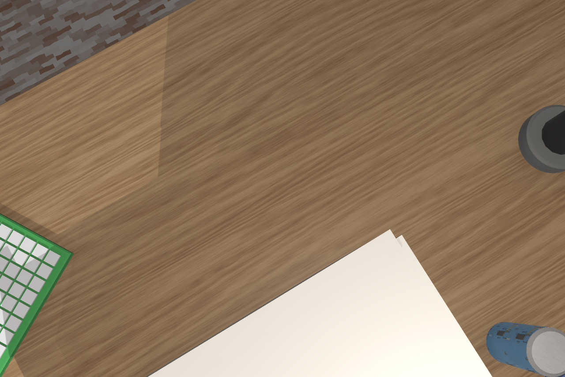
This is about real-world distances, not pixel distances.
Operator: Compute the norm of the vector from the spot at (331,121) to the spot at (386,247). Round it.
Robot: 55 centimeters.
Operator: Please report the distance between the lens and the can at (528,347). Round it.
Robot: 63 centimeters.
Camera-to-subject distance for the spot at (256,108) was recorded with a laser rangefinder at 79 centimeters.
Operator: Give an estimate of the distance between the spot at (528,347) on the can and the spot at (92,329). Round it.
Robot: 52 centimeters.
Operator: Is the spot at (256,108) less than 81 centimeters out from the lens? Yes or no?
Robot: Yes.
